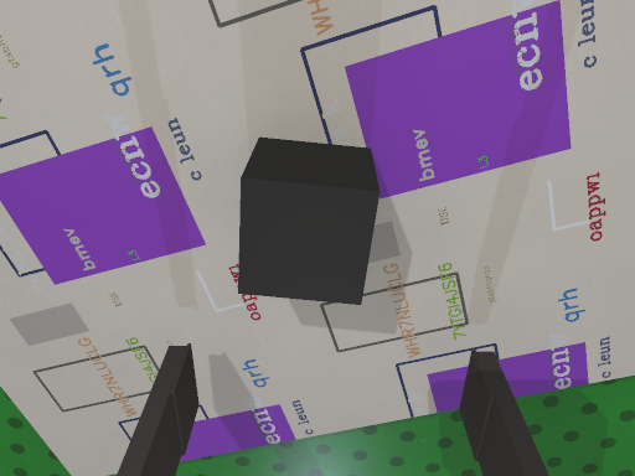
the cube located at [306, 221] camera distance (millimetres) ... 90
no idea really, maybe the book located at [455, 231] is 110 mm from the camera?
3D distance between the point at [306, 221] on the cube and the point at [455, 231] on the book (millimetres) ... 43
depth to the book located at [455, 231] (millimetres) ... 117
